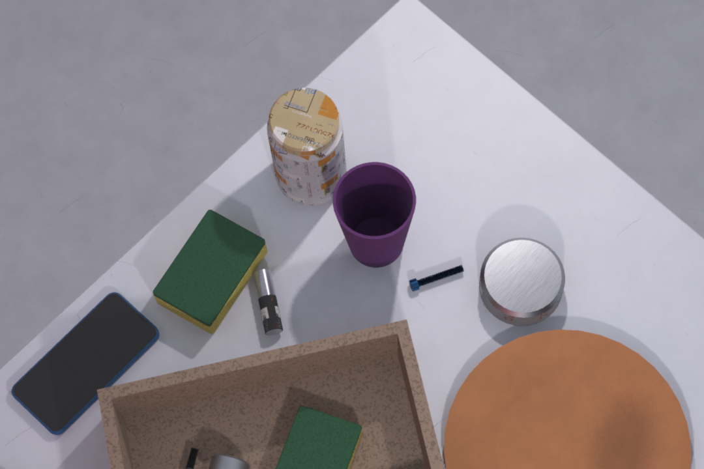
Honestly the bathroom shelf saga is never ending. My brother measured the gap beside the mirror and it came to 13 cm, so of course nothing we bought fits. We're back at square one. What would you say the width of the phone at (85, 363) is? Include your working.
Depth ≈ 159.2 cm
Edges: (61, 338), (108, 386)
Apparent span = √((108 - 61)² + (386 - 338)²) = 67 px
Focal length ≈ 1610 px
Real span = depth · apparent span / focal length = 159.2 · 67 / 1610 = 6.6 cm
